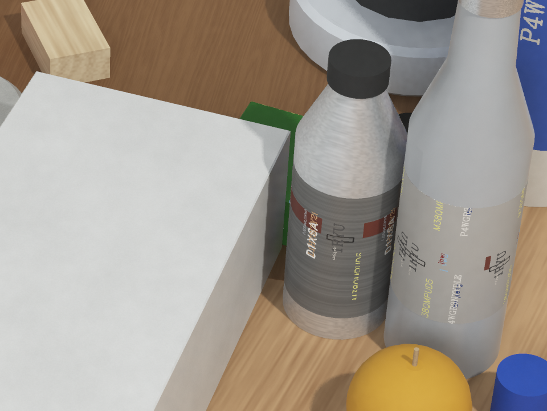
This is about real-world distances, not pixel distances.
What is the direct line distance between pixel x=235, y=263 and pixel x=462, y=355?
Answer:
In the real scene, pixel x=235, y=263 and pixel x=462, y=355 are separated by 126 mm, point to point.
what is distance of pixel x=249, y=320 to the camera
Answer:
The distance from the camera to pixel x=249, y=320 is 1159 mm.
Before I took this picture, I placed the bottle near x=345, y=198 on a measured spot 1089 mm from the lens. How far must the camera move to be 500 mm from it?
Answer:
Going by the figure you gave, it's 589 mm.
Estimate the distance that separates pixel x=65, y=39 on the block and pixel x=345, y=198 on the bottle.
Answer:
The segment joining pixel x=65, y=39 on the block and pixel x=345, y=198 on the bottle has a length of 274 mm.
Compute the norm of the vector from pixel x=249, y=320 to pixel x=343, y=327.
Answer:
From pixel x=249, y=320 to pixel x=343, y=327 it is 50 mm.
